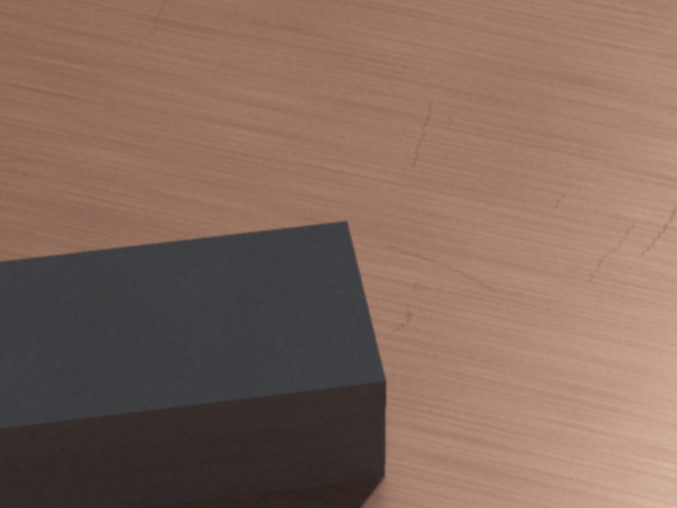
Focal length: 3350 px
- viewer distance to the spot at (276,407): 47.3 cm
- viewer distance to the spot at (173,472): 47.9 cm
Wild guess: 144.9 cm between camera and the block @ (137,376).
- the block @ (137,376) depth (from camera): 47.4 cm
